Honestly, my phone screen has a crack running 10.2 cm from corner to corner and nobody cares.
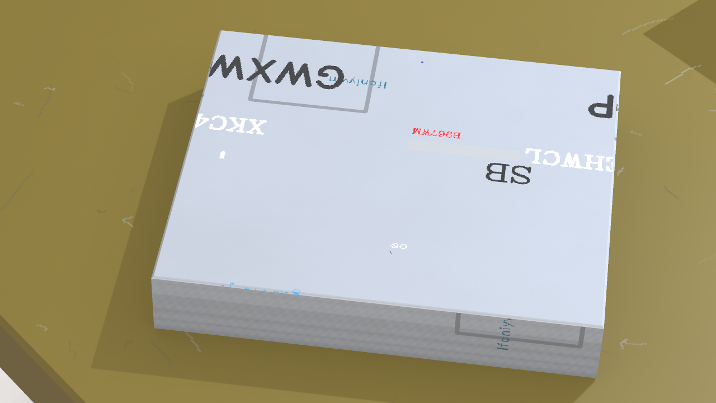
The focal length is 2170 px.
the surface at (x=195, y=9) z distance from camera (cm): 89.3
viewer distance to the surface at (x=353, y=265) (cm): 75.2
